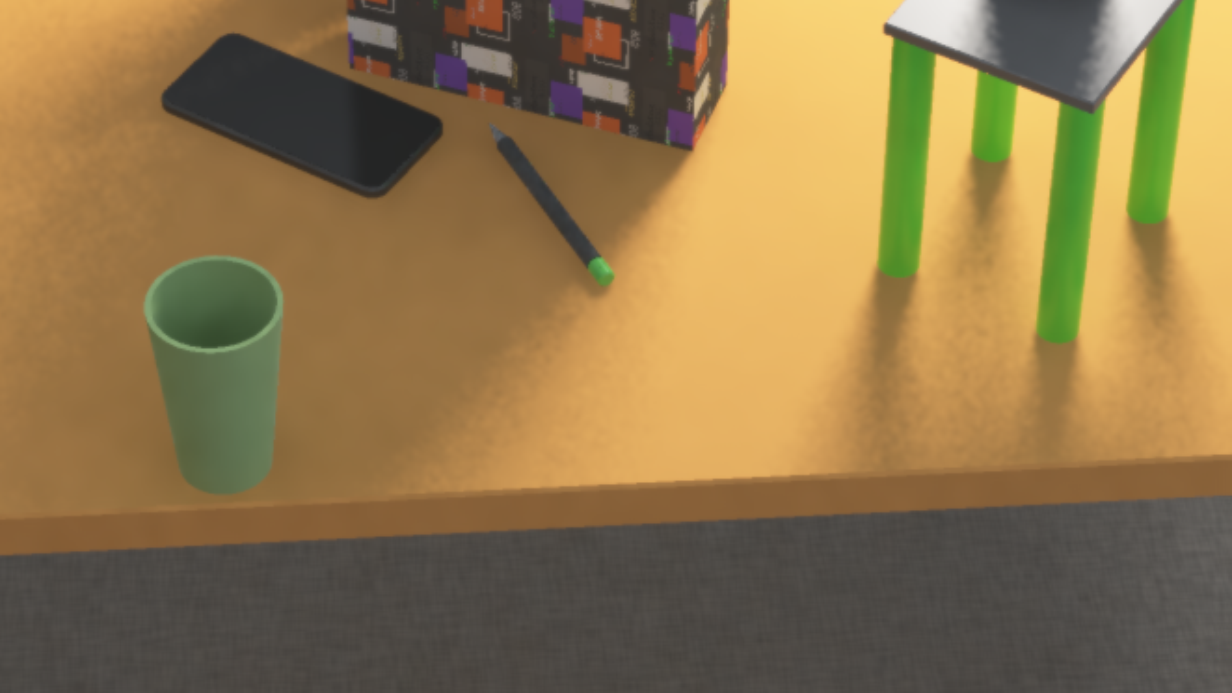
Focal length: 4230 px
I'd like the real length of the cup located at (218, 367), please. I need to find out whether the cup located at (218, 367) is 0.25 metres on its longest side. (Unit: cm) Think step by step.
Depth ≈ 209.0 cm
Opposite edges: (213, 256), (213, 492)
Size in pixels = 492 - 256 = 236 px
Real size = depth · size in pixels / focal length = 209.0 · 236 / 4230 = 11.7 cm
